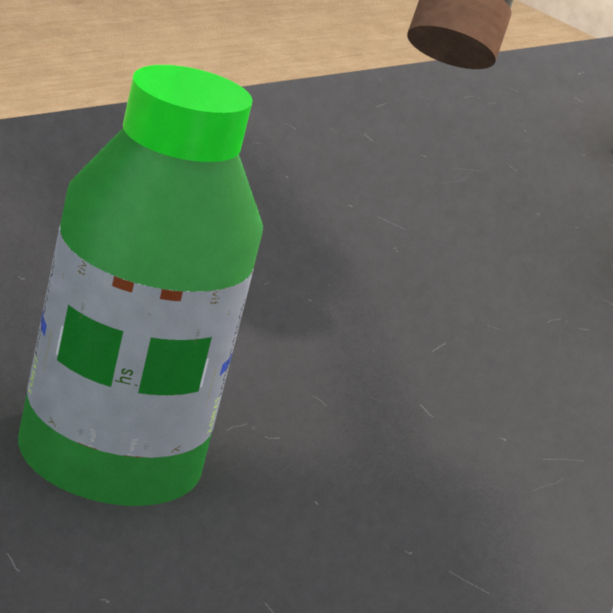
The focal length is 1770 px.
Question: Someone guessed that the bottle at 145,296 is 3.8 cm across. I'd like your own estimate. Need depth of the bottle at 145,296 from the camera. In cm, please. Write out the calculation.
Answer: True size: about 4.9 cm
Edges: (52, 264), (243, 306)
Size in pixels = sqrt((243 - 52)^2 + (306 - 264)^2) = 196 px
Depth = focal length * true size / size in pixels = 1770 * 4.9 / 196 = 44.2 cm
